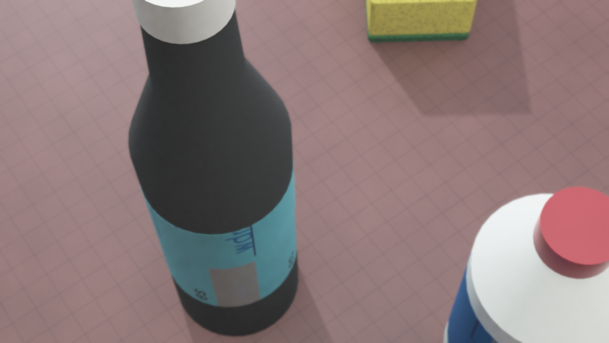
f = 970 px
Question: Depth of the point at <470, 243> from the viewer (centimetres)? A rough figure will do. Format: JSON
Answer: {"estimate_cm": 48}

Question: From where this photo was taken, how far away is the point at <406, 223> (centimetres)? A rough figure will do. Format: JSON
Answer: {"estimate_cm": 49}

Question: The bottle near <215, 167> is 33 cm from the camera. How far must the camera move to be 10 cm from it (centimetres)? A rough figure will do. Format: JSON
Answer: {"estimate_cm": 23}

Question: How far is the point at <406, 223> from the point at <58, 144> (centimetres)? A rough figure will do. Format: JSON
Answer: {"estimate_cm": 19}

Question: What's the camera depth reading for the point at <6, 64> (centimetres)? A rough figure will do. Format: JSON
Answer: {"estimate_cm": 54}

